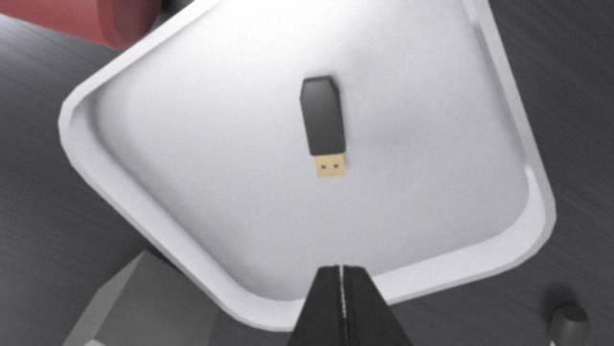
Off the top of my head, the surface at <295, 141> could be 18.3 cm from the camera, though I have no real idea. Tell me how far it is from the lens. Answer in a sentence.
The surface at <295, 141> is at a depth of 16.6 cm.
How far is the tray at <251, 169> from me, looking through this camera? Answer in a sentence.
Relative to the camera, the tray at <251, 169> sits at a depth of 17.7 cm.
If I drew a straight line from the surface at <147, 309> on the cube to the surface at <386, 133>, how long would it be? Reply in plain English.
Straight-line distance, the surface at <147, 309> on the cube to the surface at <386, 133>: 14.8 cm.
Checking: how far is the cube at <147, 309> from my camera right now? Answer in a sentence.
The camera sees the cube at <147, 309> at a depth of 19.9 cm.
